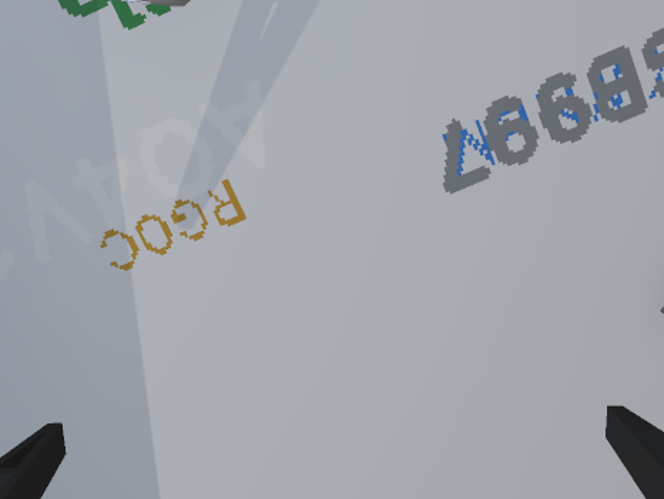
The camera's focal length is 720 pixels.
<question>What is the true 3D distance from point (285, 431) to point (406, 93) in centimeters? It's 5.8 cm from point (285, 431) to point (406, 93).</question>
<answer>5.8</answer>
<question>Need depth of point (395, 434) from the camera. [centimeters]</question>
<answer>12</answer>
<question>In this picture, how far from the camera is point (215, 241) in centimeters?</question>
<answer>11</answer>
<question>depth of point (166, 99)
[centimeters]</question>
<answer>10.4</answer>
